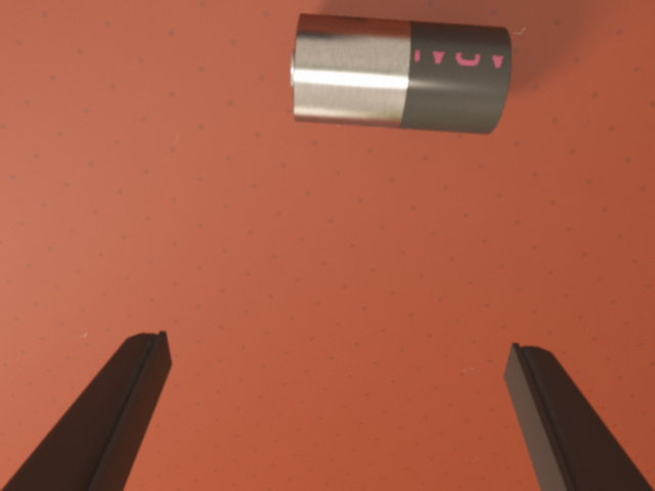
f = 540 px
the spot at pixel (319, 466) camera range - 238mm
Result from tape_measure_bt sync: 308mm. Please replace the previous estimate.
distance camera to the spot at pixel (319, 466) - 308mm
